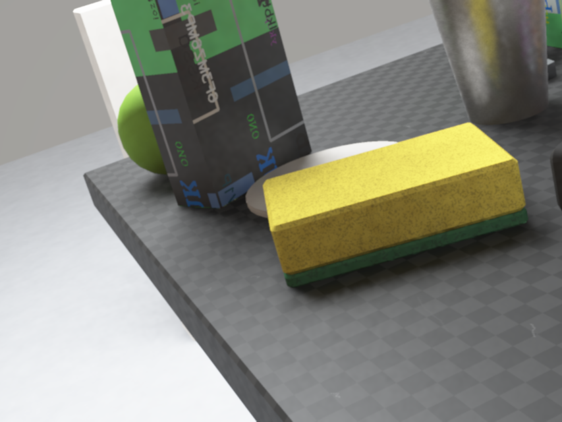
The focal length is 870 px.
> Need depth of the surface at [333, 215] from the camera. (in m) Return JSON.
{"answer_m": 0.373}
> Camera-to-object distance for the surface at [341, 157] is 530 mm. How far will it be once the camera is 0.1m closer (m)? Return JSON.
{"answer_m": 0.43}
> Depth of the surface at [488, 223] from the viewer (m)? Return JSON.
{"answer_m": 0.381}
